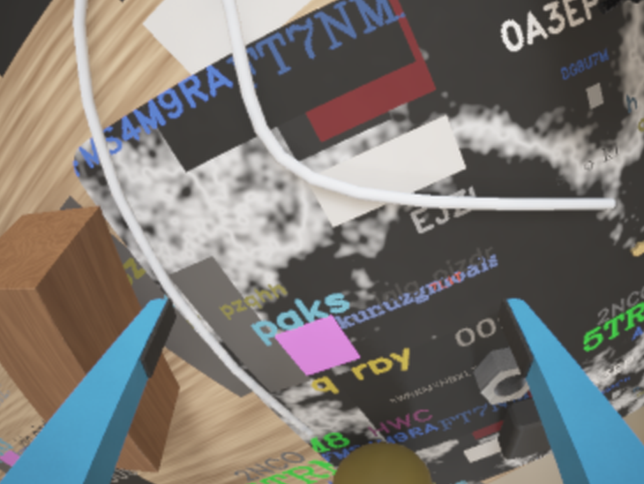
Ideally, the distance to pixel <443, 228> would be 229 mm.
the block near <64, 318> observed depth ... 146 mm
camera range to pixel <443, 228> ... 191 mm
